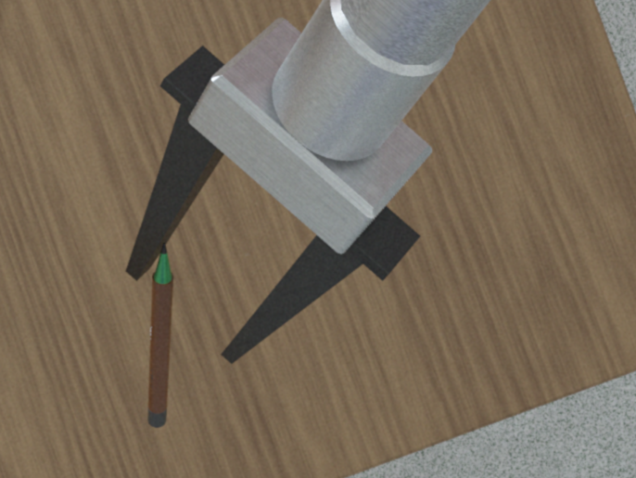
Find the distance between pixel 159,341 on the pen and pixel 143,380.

roughly 0.126 metres

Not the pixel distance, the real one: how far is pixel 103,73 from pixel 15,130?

roughly 0.057 metres

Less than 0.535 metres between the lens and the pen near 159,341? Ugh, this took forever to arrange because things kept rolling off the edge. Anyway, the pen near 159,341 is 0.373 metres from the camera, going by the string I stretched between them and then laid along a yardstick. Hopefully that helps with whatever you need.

yes

